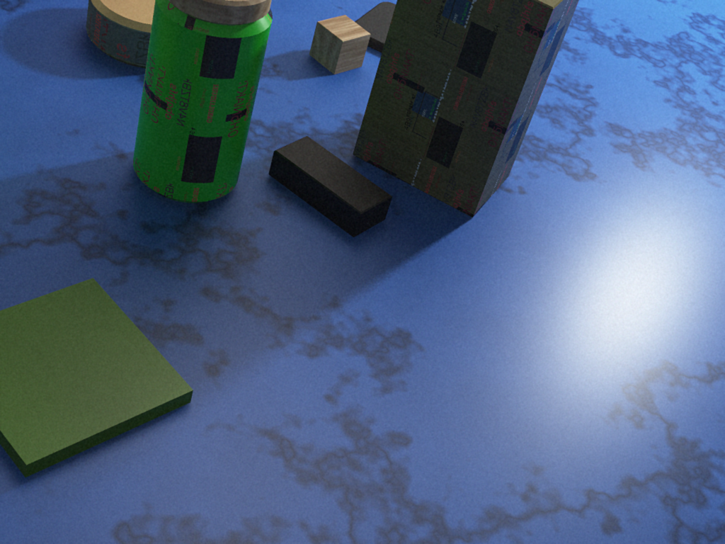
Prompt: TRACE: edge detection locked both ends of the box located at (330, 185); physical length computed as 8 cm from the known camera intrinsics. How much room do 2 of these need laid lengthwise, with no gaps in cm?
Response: 16 cm

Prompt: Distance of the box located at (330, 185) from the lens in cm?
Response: around 72.4 cm

